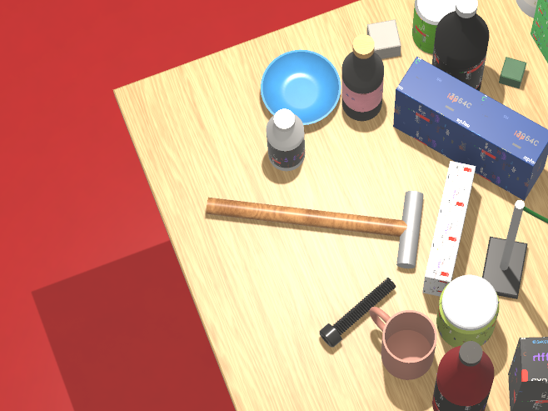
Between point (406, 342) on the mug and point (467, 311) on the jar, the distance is 0.14m.
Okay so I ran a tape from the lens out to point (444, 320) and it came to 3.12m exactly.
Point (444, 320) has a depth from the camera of 3.12m.
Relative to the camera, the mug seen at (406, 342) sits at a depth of 3.21m.
